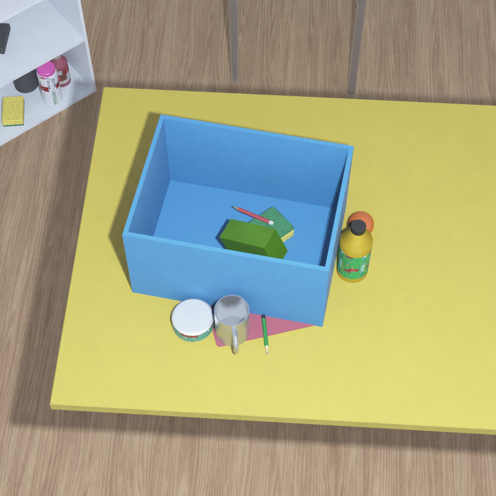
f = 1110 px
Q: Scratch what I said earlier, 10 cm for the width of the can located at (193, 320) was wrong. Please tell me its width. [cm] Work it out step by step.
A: Depth ≈ 223.4 cm
Endpoints: (171, 320), (214, 320)
Size in the image = 214 − 171 = 43 px
Real size = depth × size in the image ÷ focal length = 223.4 × 43 ÷ 1110 = 8.7 cm
